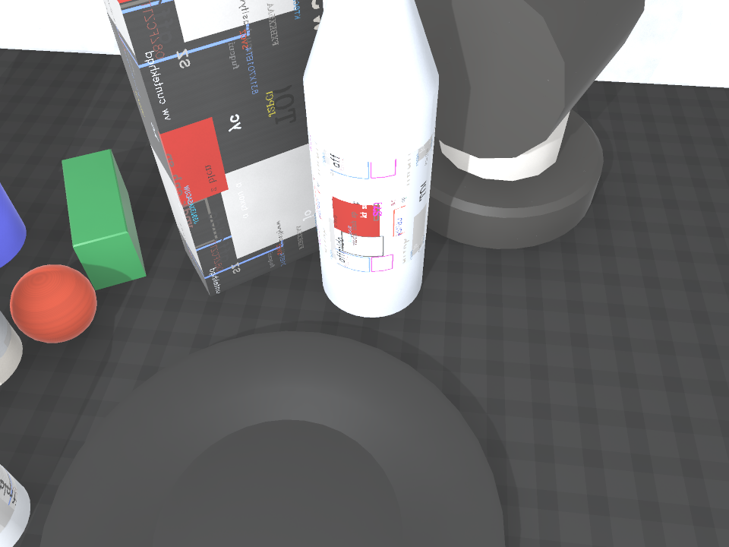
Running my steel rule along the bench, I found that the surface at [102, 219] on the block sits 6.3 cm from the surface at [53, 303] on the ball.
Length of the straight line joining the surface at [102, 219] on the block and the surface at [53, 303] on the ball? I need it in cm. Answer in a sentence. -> Between the surface at [102, 219] on the block and the surface at [53, 303] on the ball, the distance is 6.3 cm.
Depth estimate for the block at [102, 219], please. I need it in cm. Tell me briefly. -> The depth at the block at [102, 219] is 39.9 cm.
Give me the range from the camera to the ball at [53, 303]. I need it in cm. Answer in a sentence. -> Seen from the camera, the ball at [53, 303] lies at a depth of 36.1 cm.
